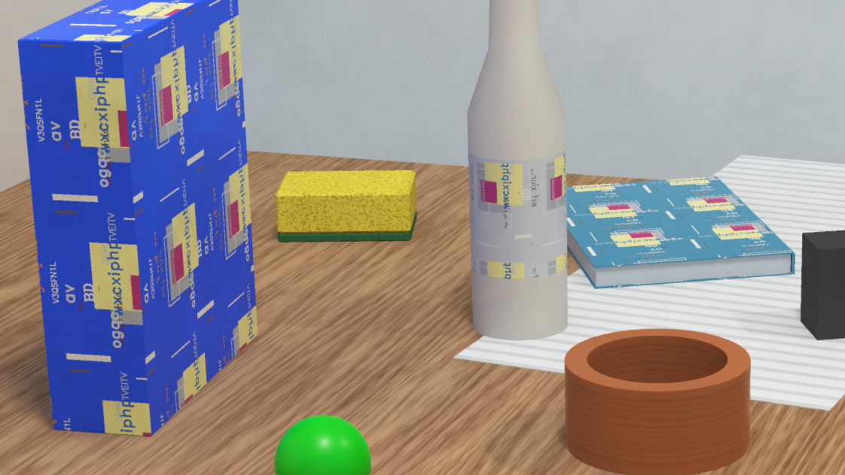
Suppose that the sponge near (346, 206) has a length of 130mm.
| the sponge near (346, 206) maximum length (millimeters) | 130 |
